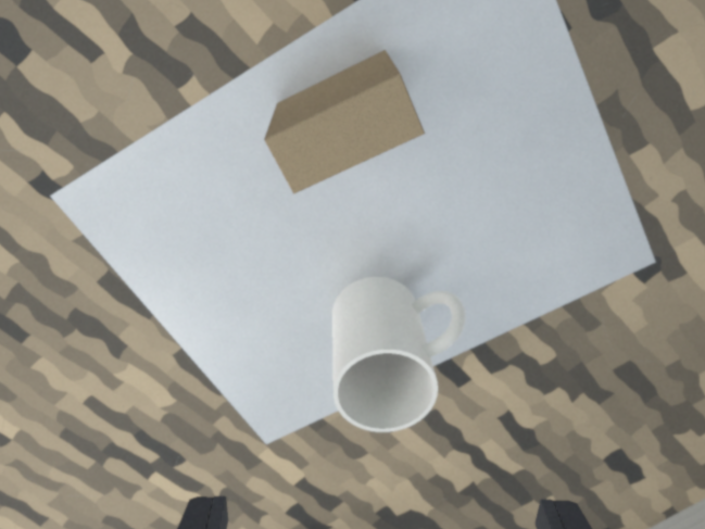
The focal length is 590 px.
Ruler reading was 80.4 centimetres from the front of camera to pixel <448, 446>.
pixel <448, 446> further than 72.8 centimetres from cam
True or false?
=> True
